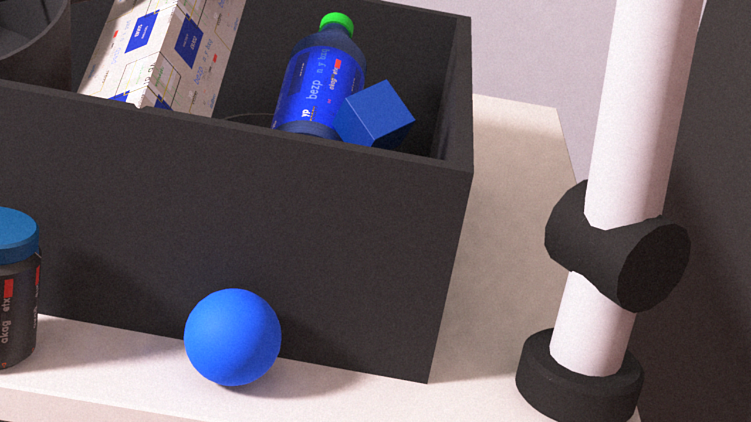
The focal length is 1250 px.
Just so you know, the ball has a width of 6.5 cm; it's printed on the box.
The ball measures 6.5 cm across.
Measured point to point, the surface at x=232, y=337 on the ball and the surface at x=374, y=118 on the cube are 21.3 cm apart.
